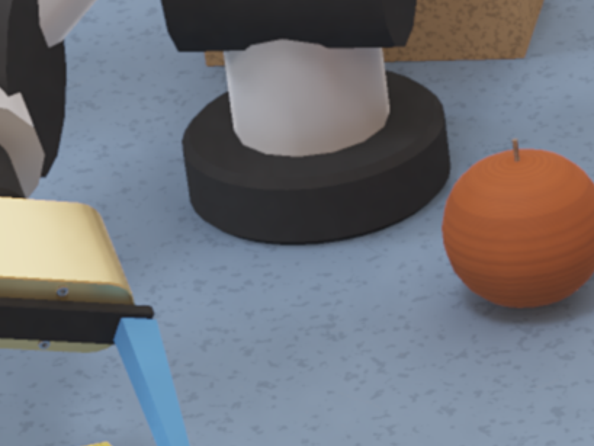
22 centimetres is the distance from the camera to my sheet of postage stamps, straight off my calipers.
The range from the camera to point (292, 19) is 222 centimetres.
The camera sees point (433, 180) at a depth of 227 centimetres.
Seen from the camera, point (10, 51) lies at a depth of 206 centimetres.
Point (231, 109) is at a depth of 229 centimetres.
